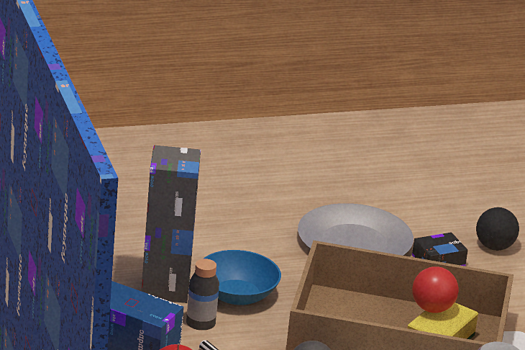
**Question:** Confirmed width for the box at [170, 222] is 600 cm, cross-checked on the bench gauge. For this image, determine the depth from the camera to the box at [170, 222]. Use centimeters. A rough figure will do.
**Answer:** Its depth is about 345 cm.

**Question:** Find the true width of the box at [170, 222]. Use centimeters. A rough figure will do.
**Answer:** Roughly 7 cm. The 600 cm figure must have the wrong number or unit.

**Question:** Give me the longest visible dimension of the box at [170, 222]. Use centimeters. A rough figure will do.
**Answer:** It measures roughly 23 cm.

